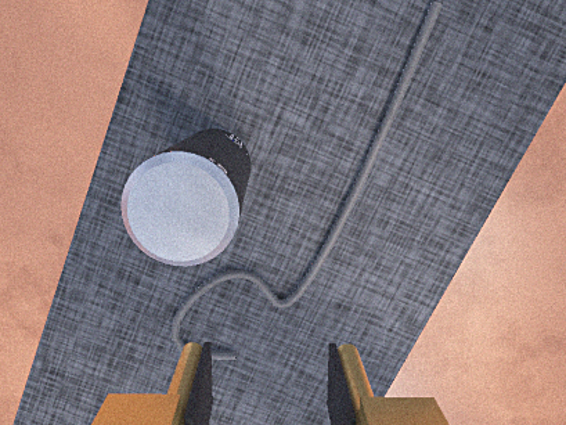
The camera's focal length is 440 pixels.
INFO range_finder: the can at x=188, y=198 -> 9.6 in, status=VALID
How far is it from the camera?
9.6 in
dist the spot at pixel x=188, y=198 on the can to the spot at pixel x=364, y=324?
Approx. 11.3 in
